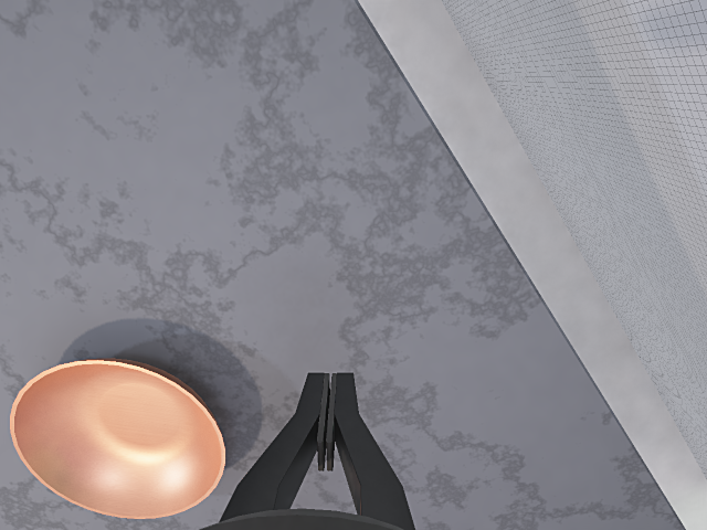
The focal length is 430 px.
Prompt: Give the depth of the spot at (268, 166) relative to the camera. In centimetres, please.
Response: Its depth is about 28.4 centimeters.

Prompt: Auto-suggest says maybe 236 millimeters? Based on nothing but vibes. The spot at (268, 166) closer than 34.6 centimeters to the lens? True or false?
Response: true

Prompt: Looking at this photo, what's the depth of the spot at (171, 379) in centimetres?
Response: Somewhere near 31 centimeters.

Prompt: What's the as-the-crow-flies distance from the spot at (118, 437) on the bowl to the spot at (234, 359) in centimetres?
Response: Close to 13.4 centimeters.

